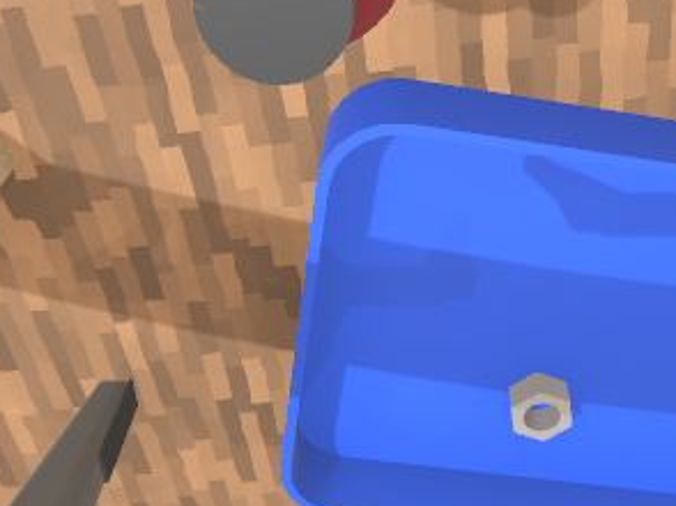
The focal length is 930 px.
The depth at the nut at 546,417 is 411mm.
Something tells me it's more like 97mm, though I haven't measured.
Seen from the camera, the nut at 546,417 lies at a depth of 411mm.
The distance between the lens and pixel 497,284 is 379mm.
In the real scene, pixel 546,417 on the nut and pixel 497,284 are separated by 75mm, point to point.
